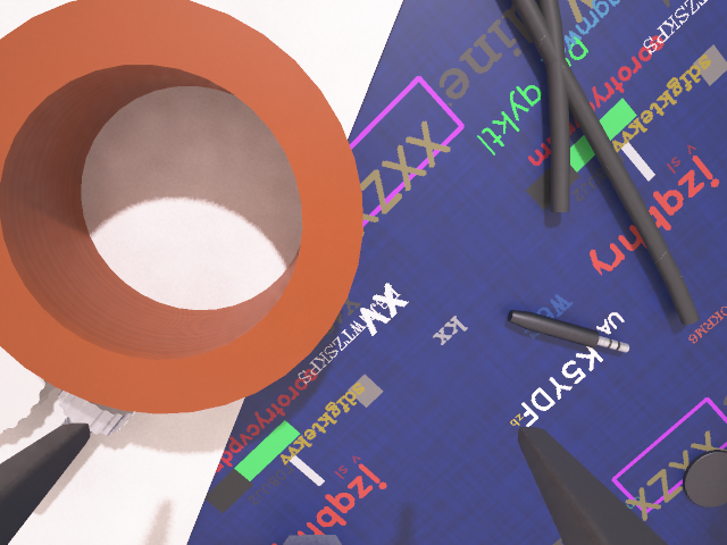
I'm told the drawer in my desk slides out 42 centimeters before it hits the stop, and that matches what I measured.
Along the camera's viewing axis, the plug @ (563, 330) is 20.4 centimeters out.
